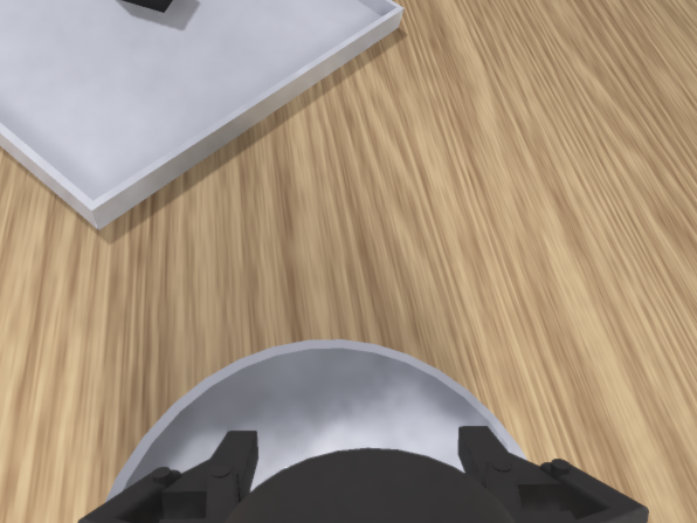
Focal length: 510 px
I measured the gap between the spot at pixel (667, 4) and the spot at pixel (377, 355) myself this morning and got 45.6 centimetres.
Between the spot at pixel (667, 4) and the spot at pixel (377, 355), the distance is 45.6 centimetres.
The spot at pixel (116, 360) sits 18.7 centimetres from the camera.
